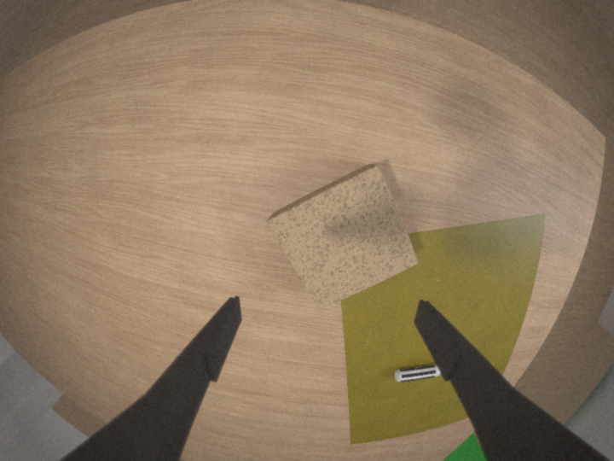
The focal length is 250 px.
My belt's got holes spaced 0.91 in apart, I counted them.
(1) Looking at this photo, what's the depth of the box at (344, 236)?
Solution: 7.8 in
